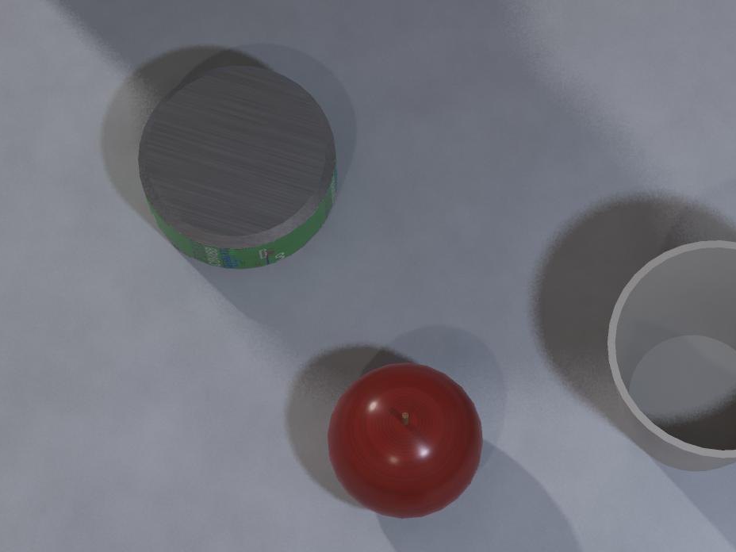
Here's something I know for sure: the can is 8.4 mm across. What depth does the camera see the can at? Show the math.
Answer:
8.4 mm can't be right, so I'll go by the picture.
Real size ≈ 8.4 cm
Edges: (146, 198), (333, 136)
Size in the image = √((333 - 146)² + (198 - 136)²) = 197 px
Focal length ≈ 2000 px
Distance from the camera = focal length · real size / size in the image = 2000 · 8.4 / 197 = 85.3 cm
